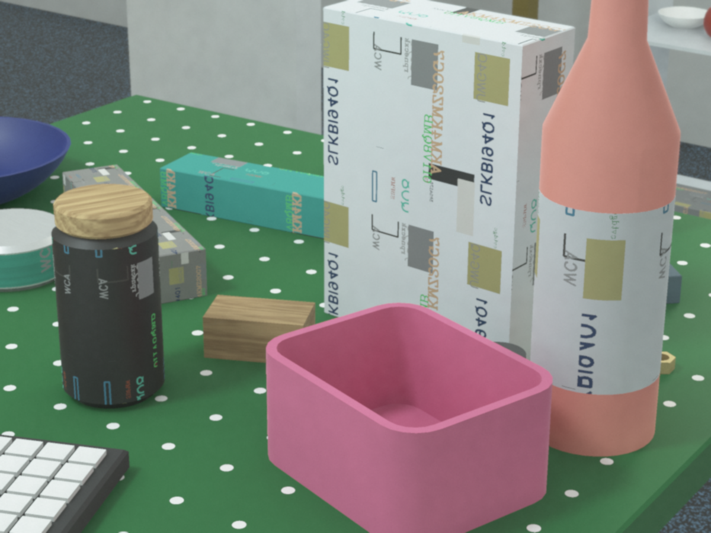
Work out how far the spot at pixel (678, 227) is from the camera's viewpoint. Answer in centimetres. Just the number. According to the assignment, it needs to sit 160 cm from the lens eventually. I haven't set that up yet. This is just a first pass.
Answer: 125.1
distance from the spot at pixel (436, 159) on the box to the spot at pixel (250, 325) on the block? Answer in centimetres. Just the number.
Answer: 16.1
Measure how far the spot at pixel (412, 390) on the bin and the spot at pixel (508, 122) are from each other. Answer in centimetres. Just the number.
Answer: 17.2
